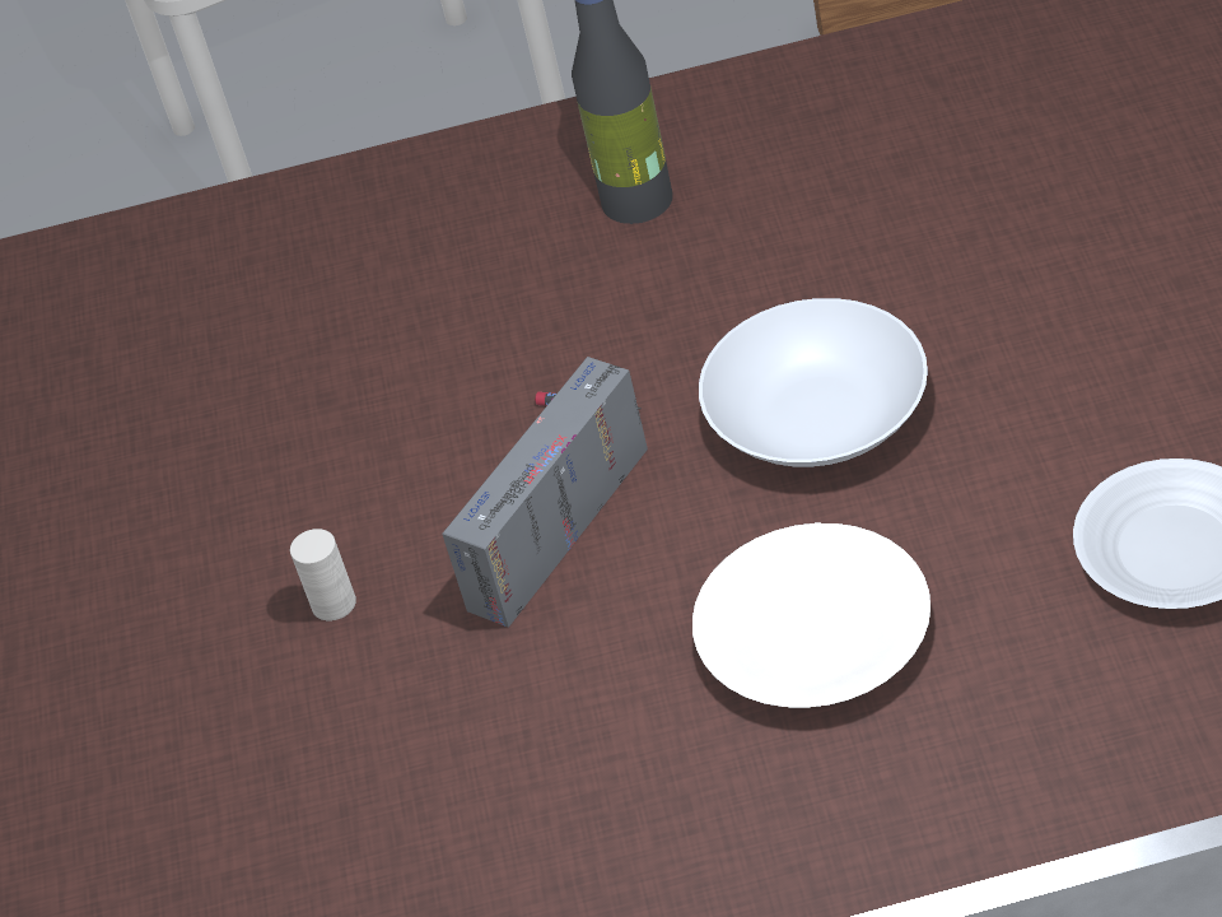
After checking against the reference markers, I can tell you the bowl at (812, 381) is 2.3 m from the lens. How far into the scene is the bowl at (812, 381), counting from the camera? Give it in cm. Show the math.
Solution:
Depth ≈ 230.0 cm (your figure)
Answer: 230.0 cm
